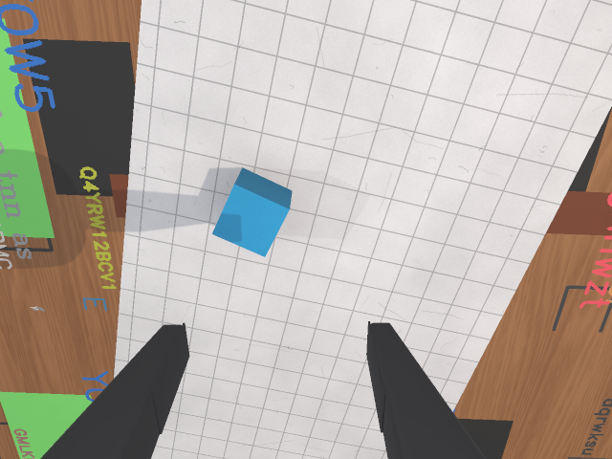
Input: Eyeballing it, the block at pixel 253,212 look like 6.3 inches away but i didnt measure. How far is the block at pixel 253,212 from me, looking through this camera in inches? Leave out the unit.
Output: 8.5
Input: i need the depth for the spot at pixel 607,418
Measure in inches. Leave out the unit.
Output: 11.9
